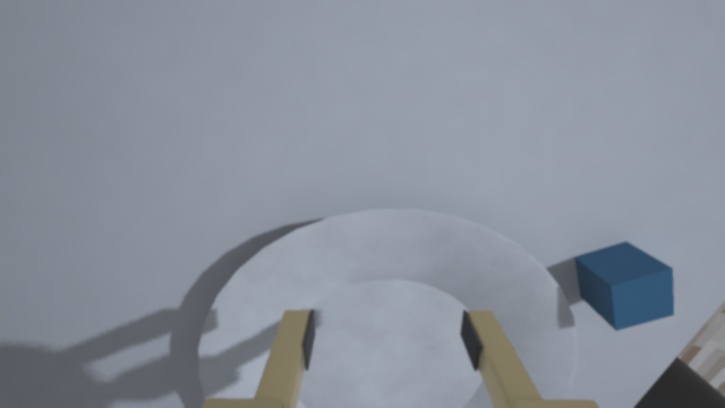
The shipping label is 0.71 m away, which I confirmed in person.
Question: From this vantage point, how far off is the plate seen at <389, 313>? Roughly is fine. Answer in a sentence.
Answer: The camera sees the plate seen at <389, 313> at a depth of 0.18 m.

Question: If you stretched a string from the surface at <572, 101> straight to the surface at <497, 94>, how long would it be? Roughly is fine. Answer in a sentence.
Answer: The 3D distance between the surface at <572, 101> and the surface at <497, 94> comes to 0.03 m.

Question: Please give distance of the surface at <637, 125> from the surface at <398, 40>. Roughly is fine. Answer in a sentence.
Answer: The 3D distance between the surface at <637, 125> and the surface at <398, 40> comes to 0.12 m.

